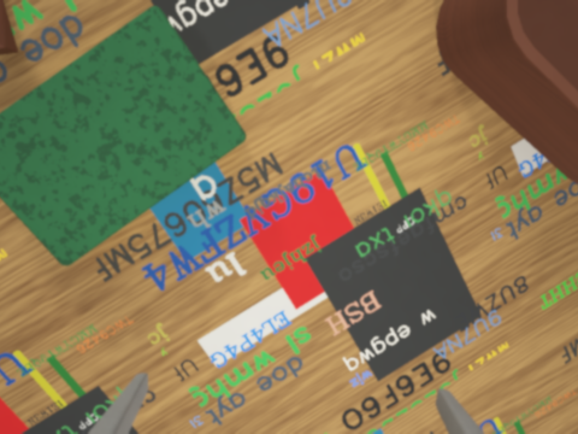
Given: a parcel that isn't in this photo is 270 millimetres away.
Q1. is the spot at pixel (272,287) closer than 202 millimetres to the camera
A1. Nope

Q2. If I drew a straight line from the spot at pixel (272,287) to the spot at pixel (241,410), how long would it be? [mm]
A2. 85 millimetres

